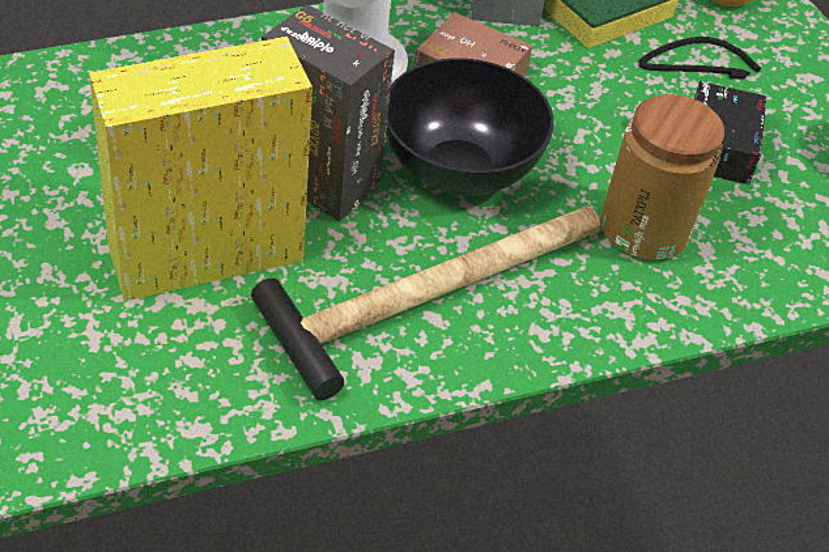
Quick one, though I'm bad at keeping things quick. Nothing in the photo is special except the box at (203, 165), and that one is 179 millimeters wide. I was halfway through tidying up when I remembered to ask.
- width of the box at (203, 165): 179 millimeters
